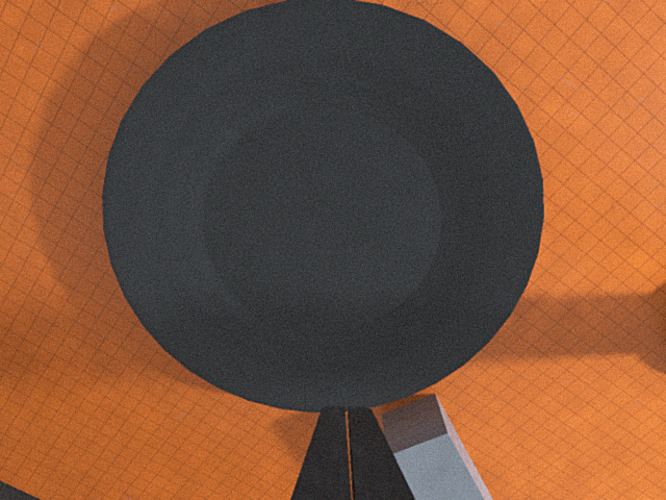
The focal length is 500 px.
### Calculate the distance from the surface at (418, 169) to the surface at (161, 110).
Around 6.1 inches.

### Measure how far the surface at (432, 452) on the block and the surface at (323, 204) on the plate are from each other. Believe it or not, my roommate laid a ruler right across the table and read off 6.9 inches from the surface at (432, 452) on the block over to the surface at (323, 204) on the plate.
From what you told me, 6.9 inches.

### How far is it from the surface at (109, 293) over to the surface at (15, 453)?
I get 6.6 inches.

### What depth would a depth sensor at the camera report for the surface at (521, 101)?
Depth: 10.8 inches.

